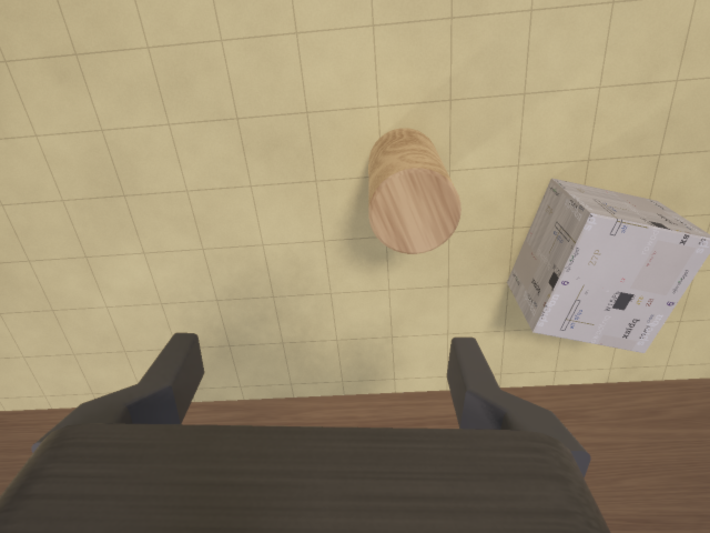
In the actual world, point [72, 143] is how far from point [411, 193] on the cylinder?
Approx. 0.196 metres
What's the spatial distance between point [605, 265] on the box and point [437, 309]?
Approx. 0.107 metres
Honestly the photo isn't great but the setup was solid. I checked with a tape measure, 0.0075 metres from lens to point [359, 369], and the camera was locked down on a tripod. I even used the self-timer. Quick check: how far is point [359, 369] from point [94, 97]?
Approx. 0.231 metres
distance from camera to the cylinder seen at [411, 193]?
Approx. 0.185 metres
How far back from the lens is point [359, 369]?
Roughly 0.328 metres. The 0.0075 metres figure must have the wrong number or unit.
